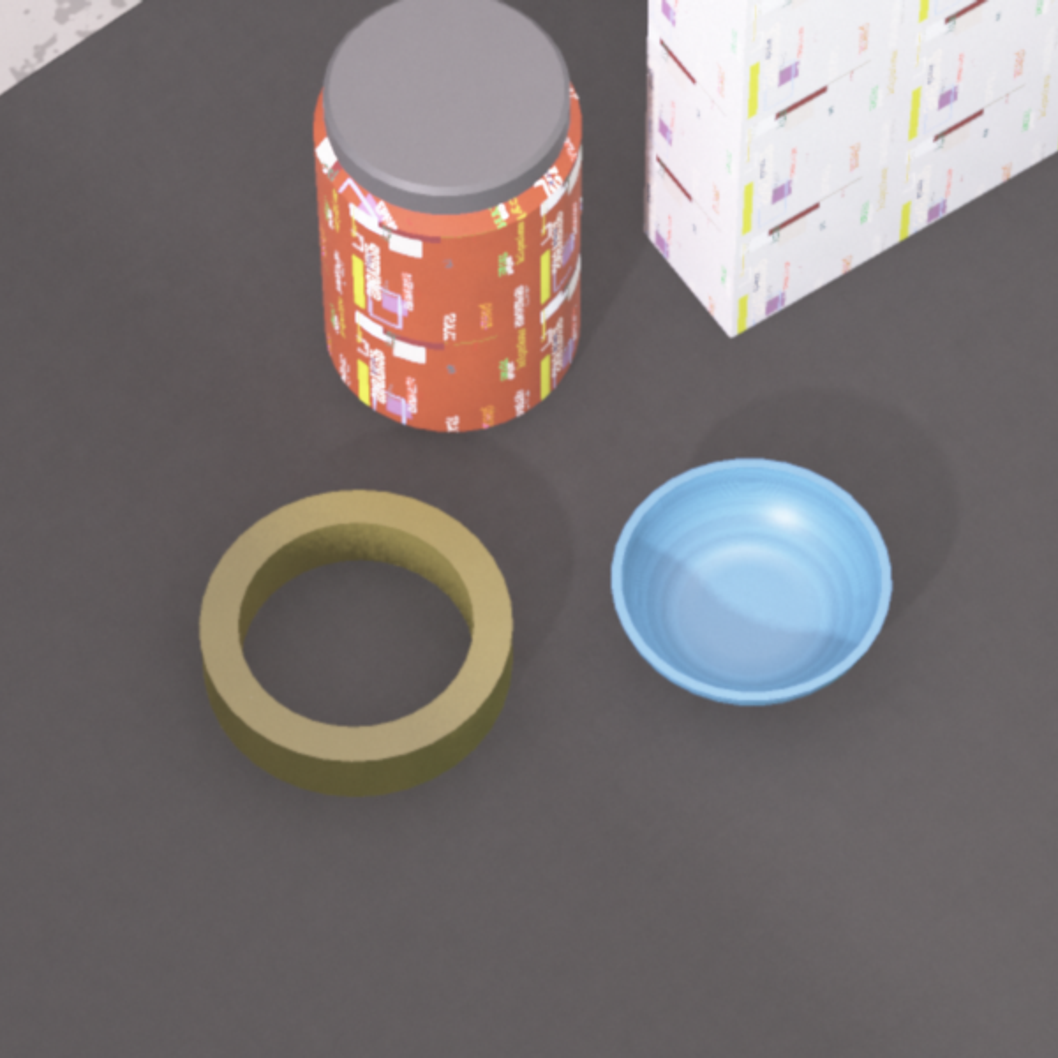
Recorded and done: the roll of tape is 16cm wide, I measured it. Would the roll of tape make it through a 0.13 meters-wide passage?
No.
